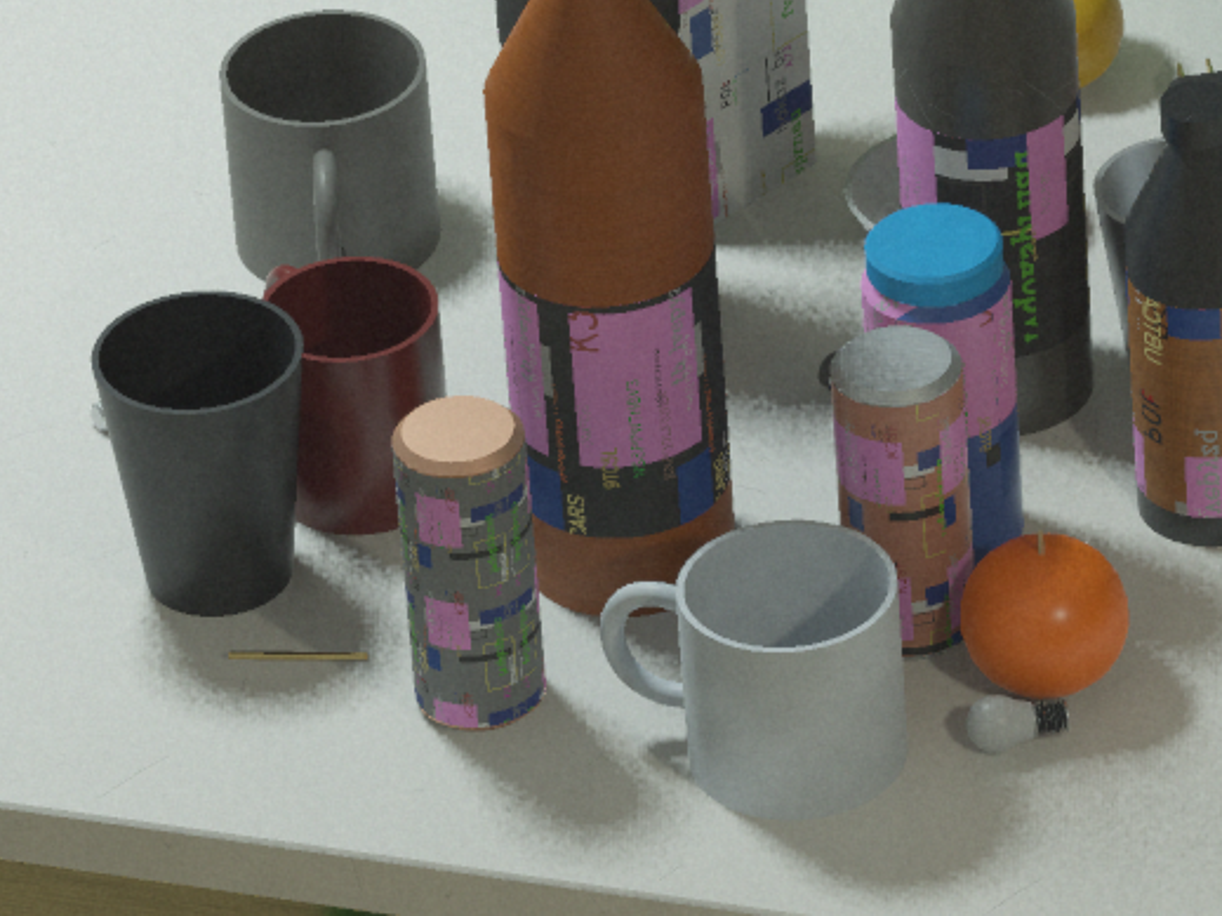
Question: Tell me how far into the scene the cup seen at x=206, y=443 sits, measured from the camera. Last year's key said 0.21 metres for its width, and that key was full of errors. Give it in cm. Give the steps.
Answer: Real span ~ 7.4 cm
Edges: (114, 453), (297, 453)
Span in the image = 297 - 114 = 183 px
Focal length ~ 11860 px
Distance from the camera = focal length * real span / span in the image = 11860 * 7.4 / 183 = 479.6 cm
